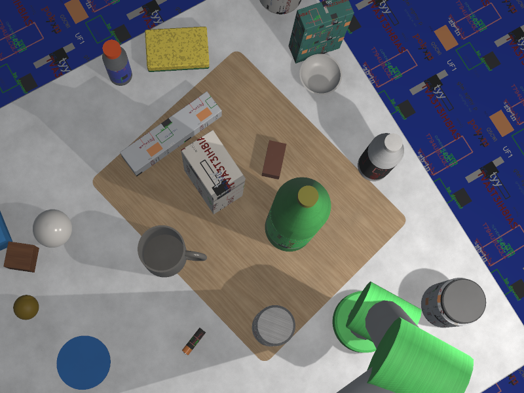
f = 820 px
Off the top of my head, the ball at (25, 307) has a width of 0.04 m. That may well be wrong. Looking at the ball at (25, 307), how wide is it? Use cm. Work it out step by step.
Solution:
Distance ≈ 140.1 cm
Edges: (13, 307), (38, 307)
Size in the image = 38 - 13 = 25 px
Real size = distance × size in the image / focal length = 140.1 × 25 / 820 = 4.3 cm
